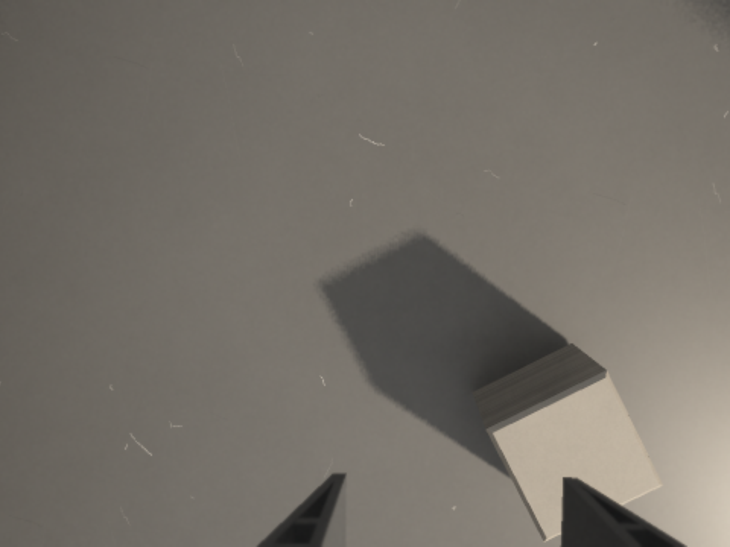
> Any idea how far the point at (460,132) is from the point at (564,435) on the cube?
4.3 inches
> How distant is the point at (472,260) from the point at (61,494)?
7.2 inches
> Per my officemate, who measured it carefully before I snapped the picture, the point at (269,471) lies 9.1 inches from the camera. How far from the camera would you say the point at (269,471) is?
9.1 inches
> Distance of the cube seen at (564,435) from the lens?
7.1 inches
